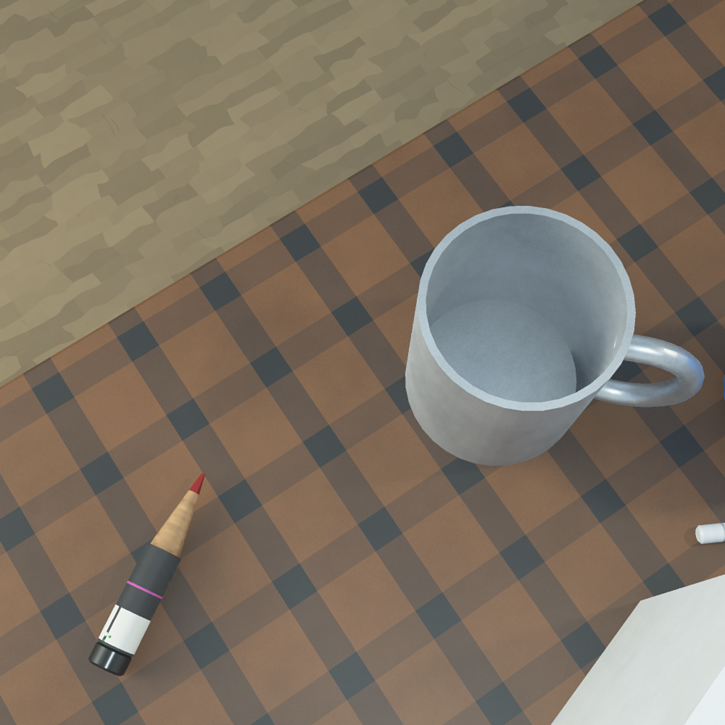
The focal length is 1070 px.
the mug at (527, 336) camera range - 475 mm
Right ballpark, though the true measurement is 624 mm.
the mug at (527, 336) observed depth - 624 mm
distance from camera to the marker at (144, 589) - 565 mm
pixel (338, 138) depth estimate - 1820 mm
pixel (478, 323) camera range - 626 mm
